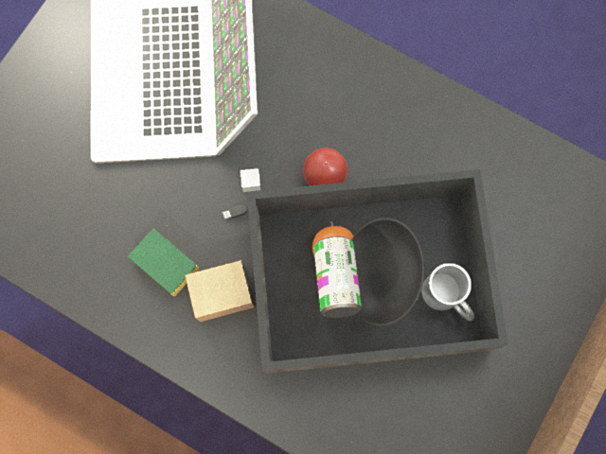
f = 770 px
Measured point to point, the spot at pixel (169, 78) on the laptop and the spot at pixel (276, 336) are 0.53 m apart.
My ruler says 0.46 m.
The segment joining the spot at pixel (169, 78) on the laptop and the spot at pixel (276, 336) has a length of 0.46 m.
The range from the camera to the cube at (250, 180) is 1.21 m.
